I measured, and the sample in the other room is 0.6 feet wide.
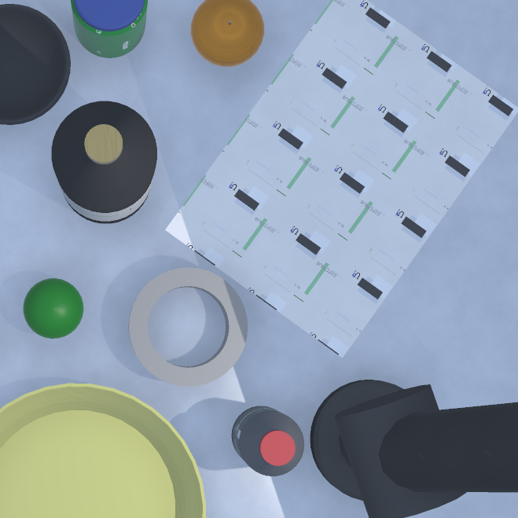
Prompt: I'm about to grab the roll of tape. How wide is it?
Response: My estimate is 0.4 feet.

